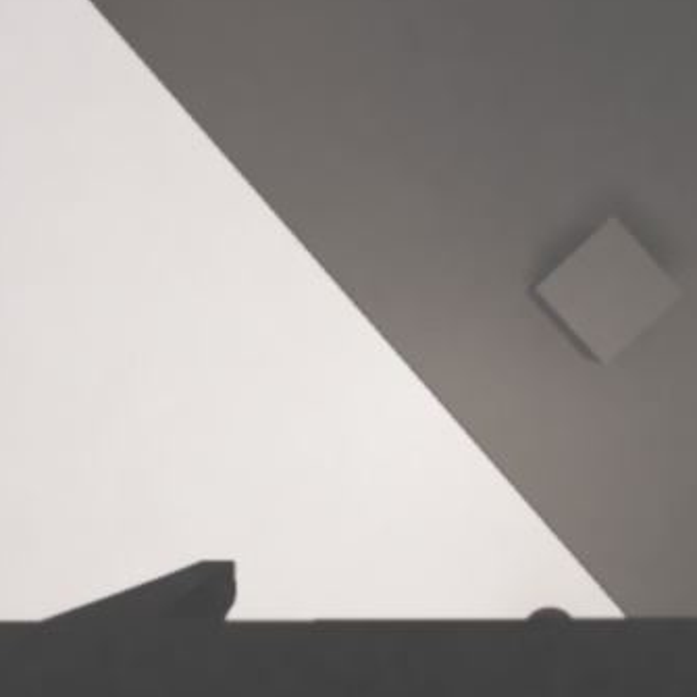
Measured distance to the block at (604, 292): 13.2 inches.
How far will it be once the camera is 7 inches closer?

6.2 inches

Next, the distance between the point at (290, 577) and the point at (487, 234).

37.1 inches

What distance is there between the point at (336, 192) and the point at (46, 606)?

45.7 inches

